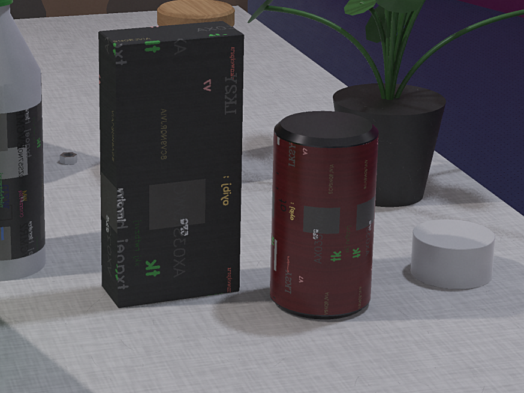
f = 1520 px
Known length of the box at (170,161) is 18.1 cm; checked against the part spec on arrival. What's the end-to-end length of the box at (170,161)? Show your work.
Real size ≈ 18.1 cm (as stated)
So the length is 18.1 cm.
